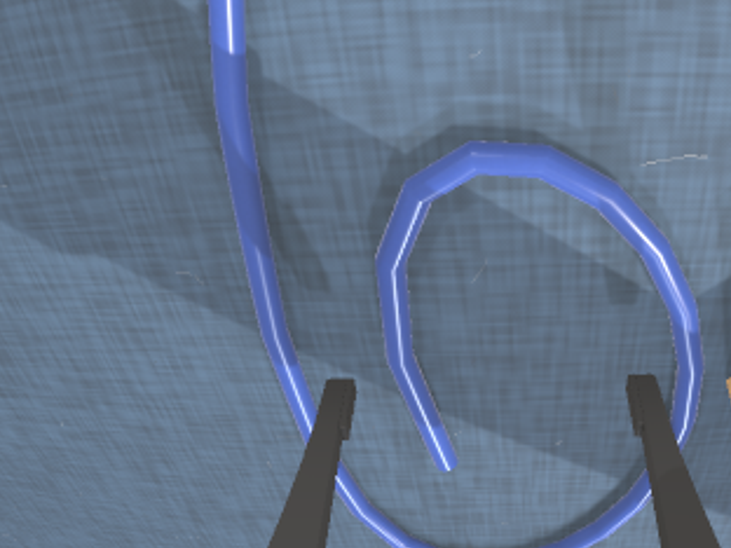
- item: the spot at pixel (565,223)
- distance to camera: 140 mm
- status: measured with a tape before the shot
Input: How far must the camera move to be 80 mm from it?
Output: 60 mm
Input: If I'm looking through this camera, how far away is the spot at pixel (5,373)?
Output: 207 mm
